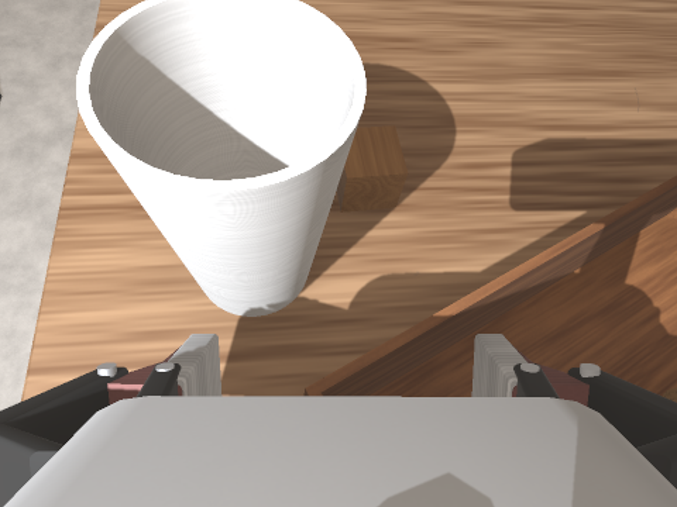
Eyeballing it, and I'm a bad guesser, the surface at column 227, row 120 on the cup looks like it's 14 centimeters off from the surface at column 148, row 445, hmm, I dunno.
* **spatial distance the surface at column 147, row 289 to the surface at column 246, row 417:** 16.4 centimeters
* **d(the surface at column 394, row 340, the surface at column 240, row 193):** 5.7 centimeters
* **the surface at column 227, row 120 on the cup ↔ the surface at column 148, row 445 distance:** 14.1 centimeters
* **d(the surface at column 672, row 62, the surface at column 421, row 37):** 17.2 centimeters
